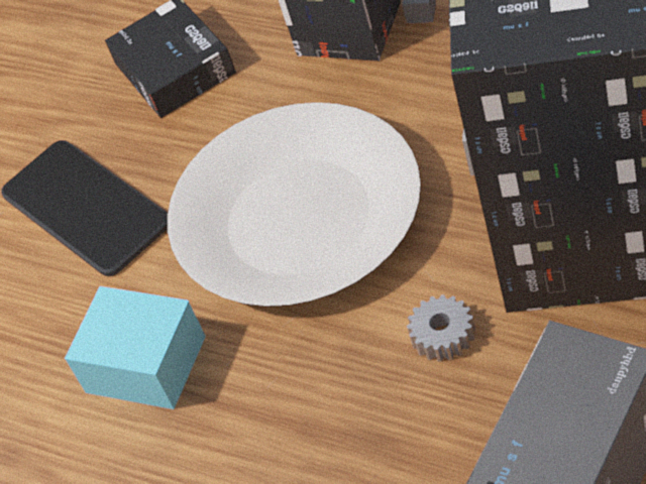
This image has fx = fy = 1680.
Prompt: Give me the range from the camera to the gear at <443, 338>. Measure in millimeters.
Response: 1137 mm

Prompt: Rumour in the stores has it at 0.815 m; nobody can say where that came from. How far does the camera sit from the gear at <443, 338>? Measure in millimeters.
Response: 1137 mm

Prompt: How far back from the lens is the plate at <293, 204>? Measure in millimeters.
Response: 1255 mm

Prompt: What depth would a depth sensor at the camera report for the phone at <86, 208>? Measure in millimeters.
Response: 1292 mm

